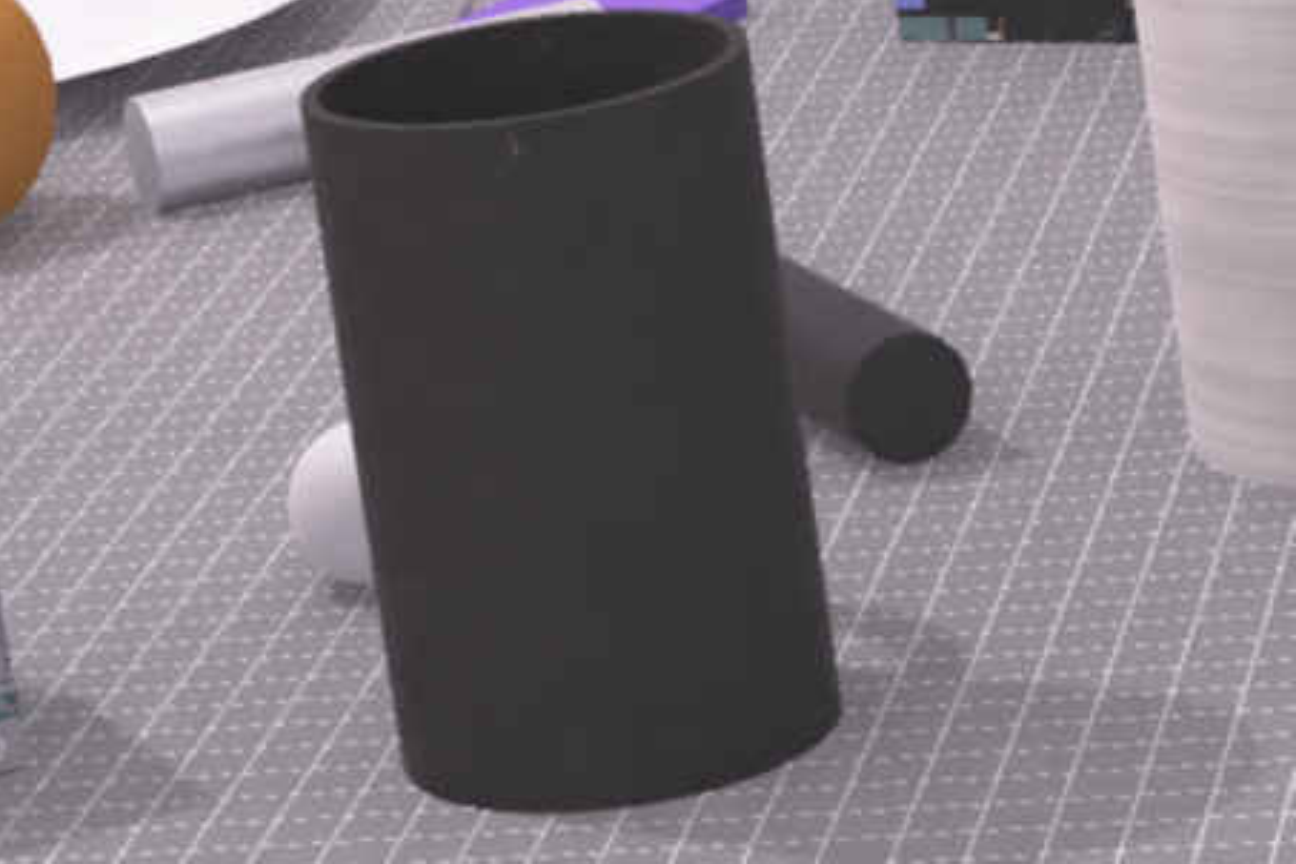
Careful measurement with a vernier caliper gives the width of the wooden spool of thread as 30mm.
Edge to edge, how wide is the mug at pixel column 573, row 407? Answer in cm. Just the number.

7.1

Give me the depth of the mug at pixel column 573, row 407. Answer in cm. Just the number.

104.8

